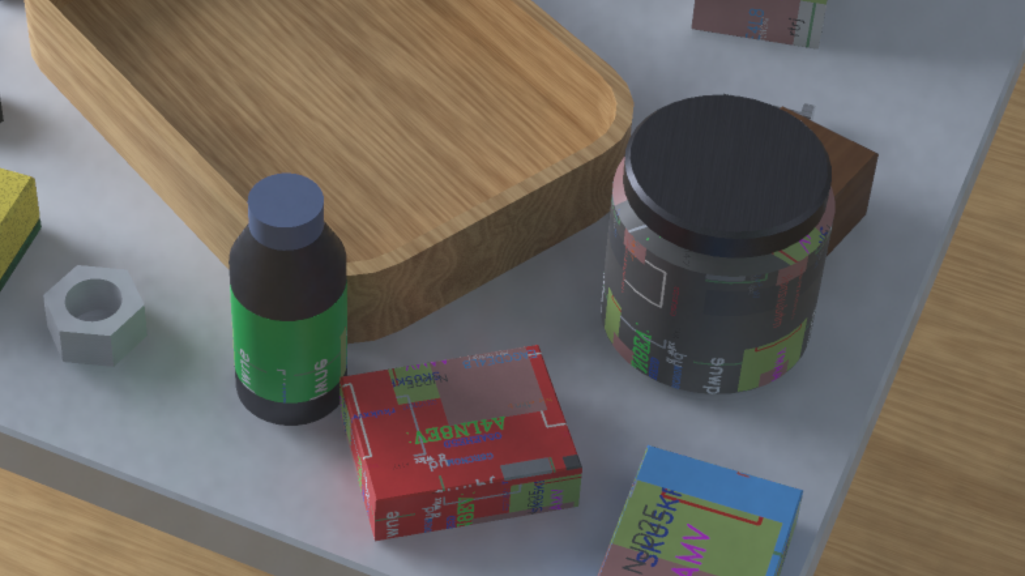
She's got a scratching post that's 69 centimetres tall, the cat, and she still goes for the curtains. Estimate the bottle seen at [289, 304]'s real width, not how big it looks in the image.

4.6 centimetres.

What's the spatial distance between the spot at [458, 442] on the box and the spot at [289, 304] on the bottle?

8.8 centimetres.

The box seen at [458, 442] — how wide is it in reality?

8.7 centimetres.

